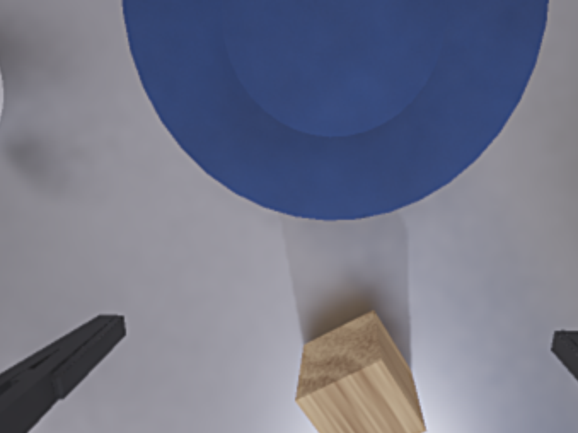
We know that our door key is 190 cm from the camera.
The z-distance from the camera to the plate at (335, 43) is 17.4 cm.
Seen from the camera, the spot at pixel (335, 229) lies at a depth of 20 cm.
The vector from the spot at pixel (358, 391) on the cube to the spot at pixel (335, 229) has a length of 7.4 cm.
